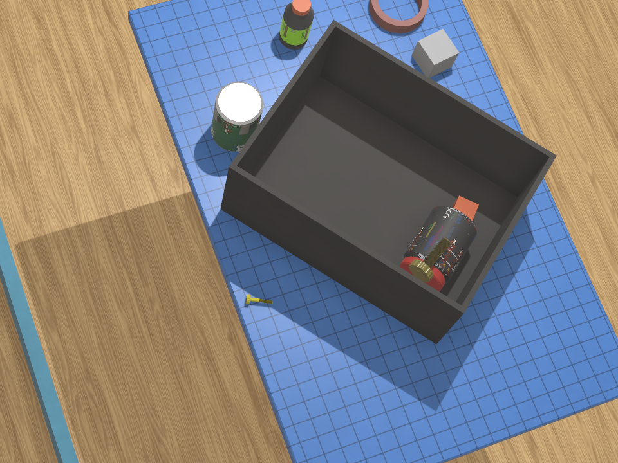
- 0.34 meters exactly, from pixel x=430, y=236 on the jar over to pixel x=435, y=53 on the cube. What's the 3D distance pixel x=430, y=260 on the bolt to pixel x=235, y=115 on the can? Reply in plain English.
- The 3D distance between pixel x=430, y=260 on the bolt and pixel x=235, y=115 on the can comes to 0.37 meters.
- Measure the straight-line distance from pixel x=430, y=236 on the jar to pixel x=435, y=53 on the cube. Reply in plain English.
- As the crow flies, pixel x=430, y=236 on the jar to pixel x=435, y=53 on the cube is 0.34 meters.
